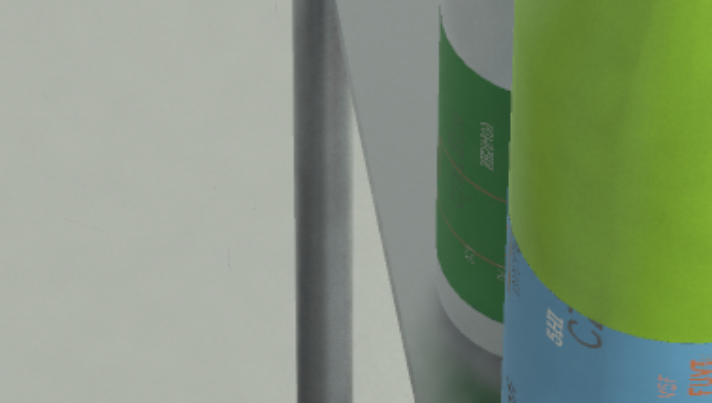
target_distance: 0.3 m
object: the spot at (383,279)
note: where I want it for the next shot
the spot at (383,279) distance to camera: 3.2 m
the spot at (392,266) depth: 1.7 m
